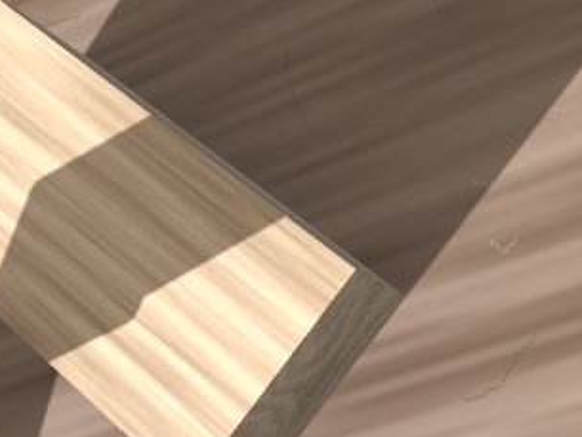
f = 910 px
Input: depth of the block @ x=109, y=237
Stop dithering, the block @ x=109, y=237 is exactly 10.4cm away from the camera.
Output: 10.4cm.
